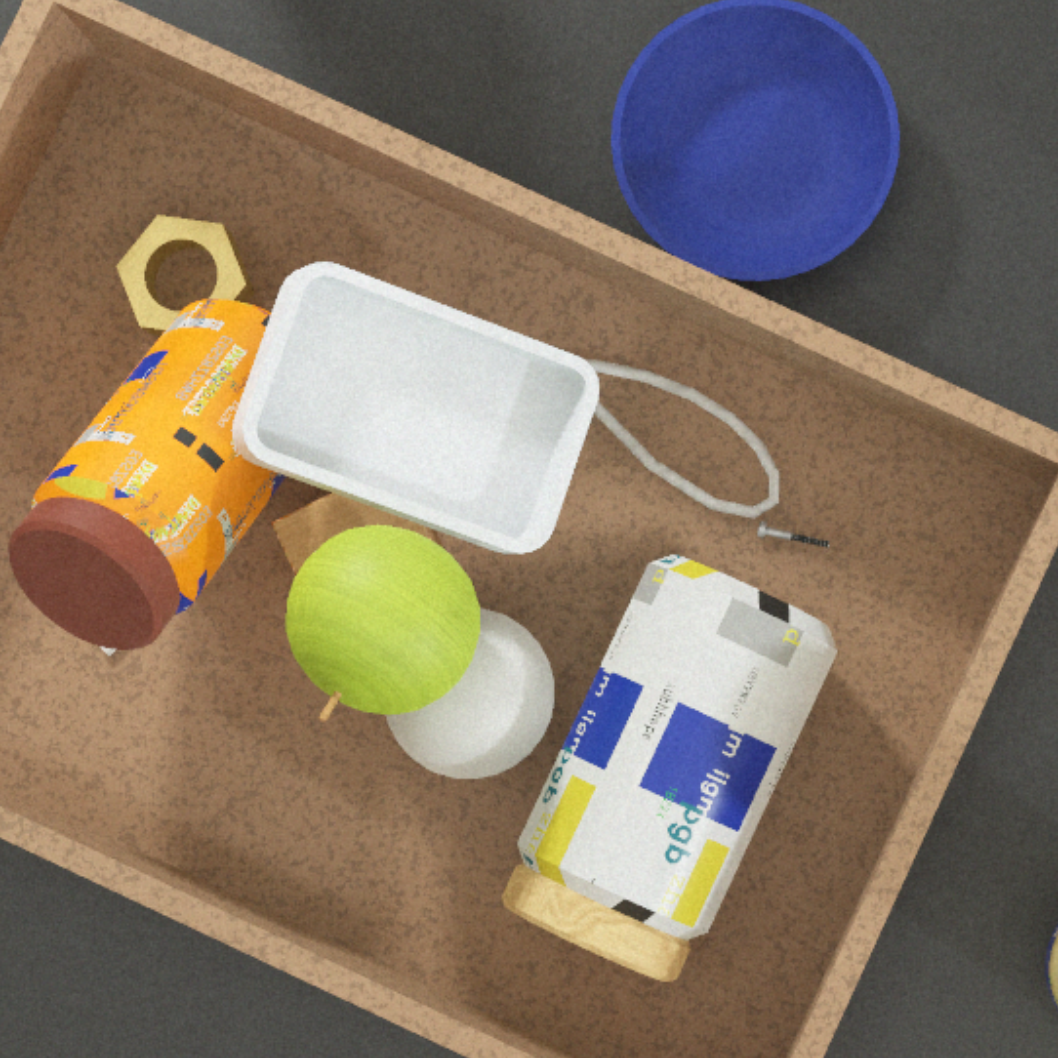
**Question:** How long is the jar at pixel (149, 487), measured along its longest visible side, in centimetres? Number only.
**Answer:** 9.9

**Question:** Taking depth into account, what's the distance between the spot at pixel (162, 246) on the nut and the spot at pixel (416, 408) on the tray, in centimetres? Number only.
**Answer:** 11.8

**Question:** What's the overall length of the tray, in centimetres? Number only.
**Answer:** 11

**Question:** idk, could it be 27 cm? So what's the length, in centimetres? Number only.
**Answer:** 11

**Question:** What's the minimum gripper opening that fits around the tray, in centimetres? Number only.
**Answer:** 7

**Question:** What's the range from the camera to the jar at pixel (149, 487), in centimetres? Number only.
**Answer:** 112.9

